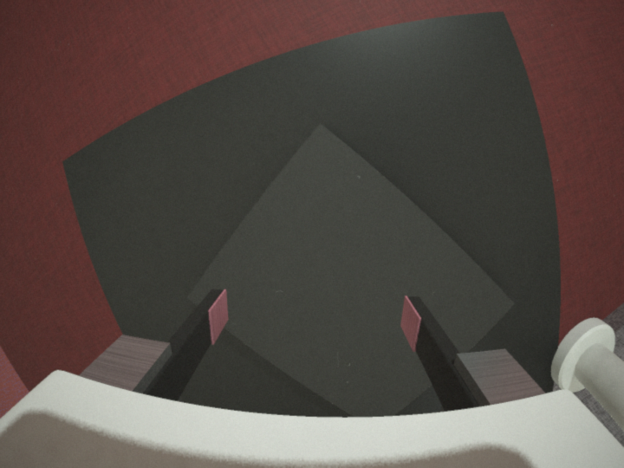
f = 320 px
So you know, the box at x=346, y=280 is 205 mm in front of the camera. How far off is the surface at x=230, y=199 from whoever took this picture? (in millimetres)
218

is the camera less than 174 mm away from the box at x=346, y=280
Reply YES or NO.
NO

